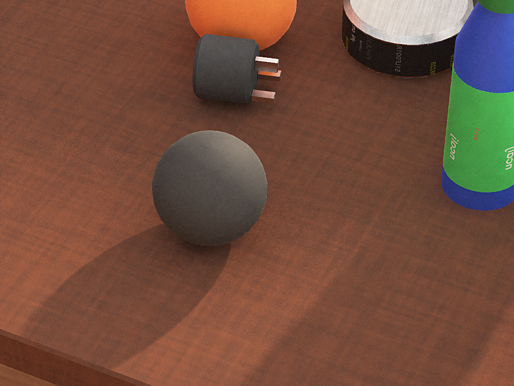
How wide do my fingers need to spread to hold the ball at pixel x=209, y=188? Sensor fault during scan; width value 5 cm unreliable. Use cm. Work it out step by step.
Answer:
Distance ≈ 101.5 cm
Edge pixels: (168, 147), (250, 229)
Apparent span = √((250 − 168)² + (229 − 147)²) = 116 px
Focal length ≈ 1780 px
Actual span = distance × apparent span ÷ focal length = 101.5 × 116 ÷ 1780 = 6.6 cm
